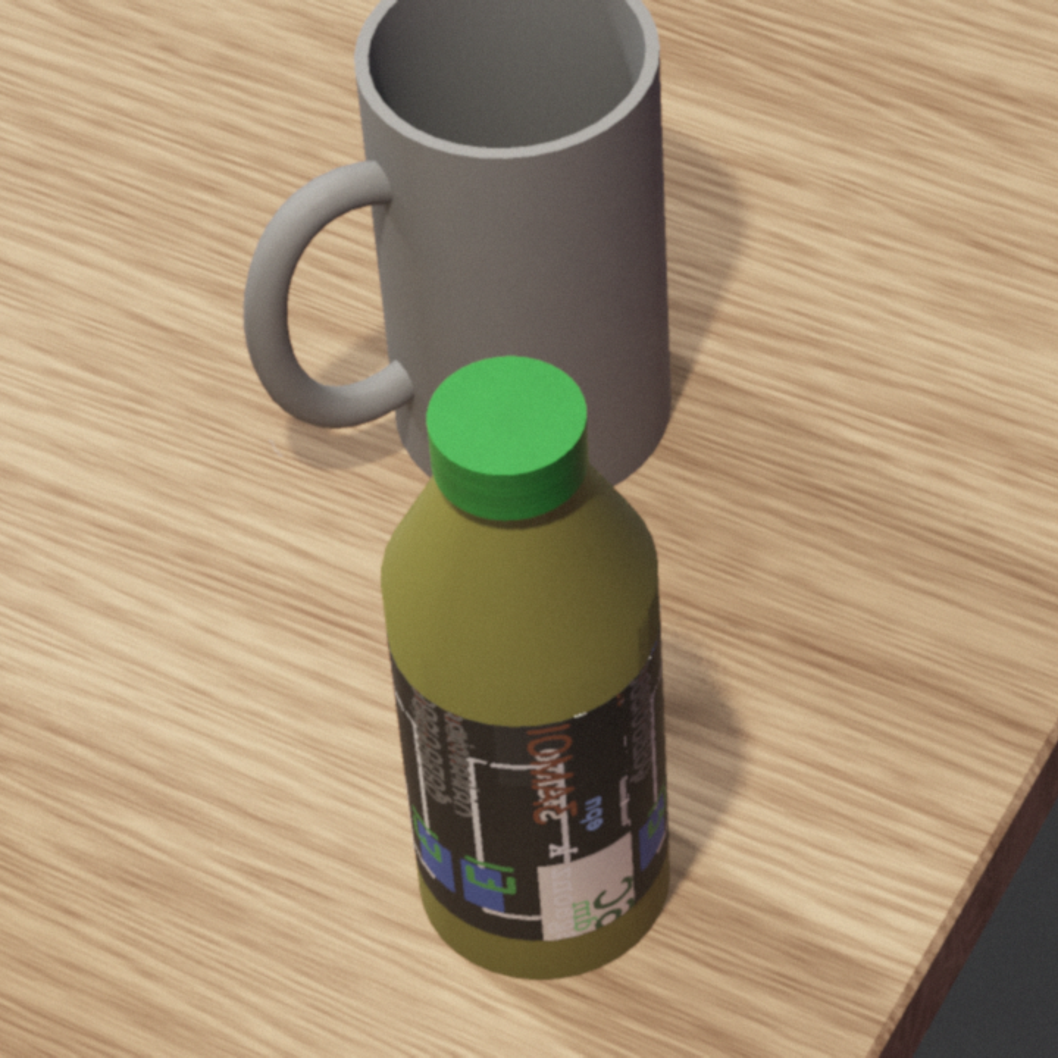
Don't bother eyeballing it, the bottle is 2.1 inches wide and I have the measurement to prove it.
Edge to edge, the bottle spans 2.1 inches.
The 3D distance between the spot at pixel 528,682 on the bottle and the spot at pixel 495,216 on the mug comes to 5.2 inches.
